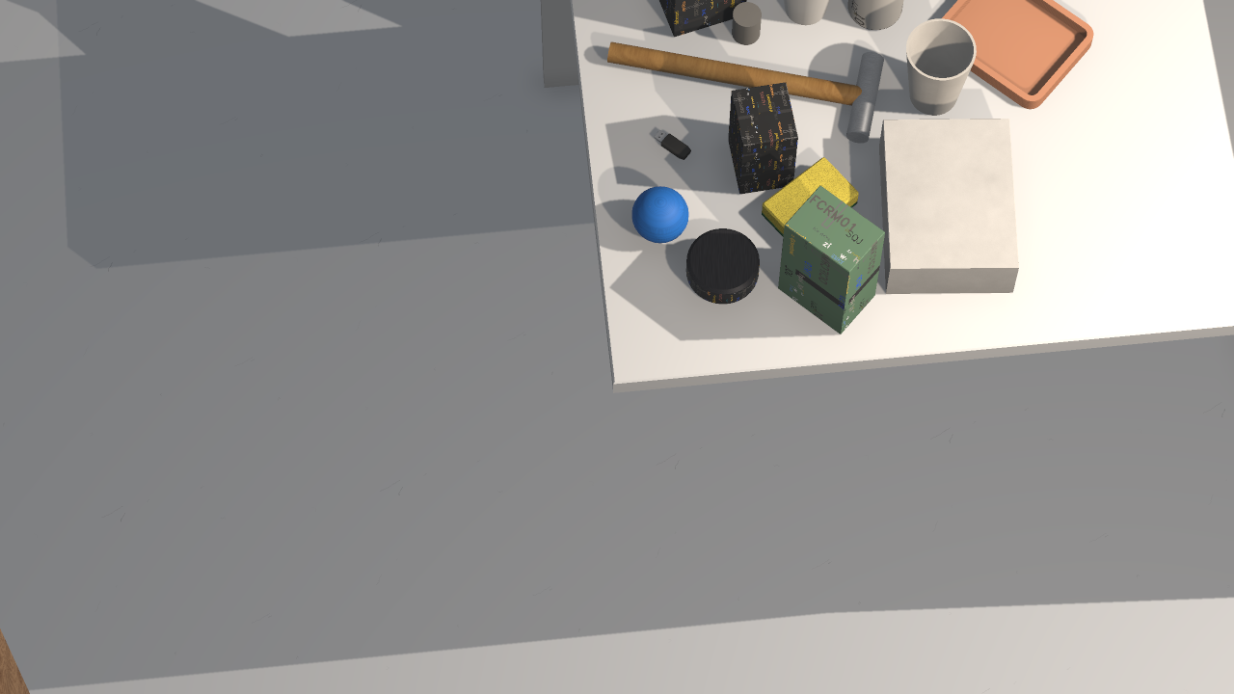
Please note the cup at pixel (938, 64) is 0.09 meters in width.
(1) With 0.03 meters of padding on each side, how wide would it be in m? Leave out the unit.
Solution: 0.15
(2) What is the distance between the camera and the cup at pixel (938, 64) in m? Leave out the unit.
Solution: 5.04
